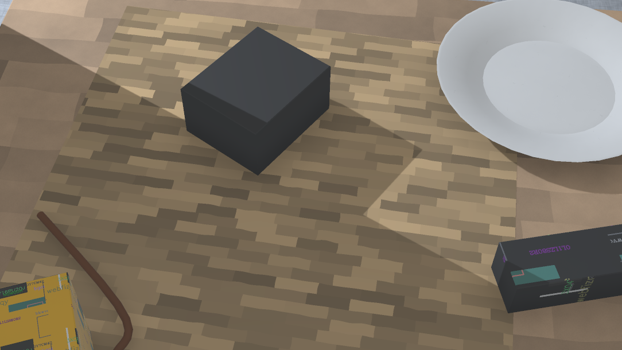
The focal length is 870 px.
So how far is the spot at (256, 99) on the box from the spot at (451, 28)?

24.4 cm

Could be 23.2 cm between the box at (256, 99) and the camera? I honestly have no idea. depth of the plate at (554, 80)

88.3 cm

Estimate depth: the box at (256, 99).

78.6 cm

